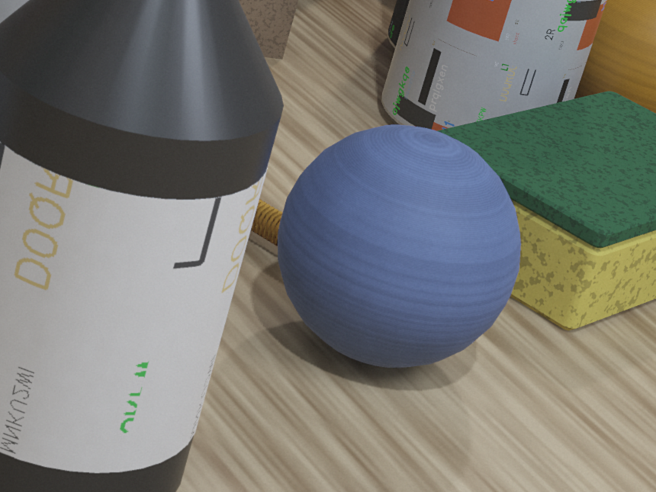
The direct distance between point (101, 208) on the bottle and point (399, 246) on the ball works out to 12.2 centimeters.
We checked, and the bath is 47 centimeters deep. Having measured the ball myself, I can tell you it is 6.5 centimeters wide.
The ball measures 6.5 centimeters across.
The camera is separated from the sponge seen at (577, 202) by 62.2 centimeters.
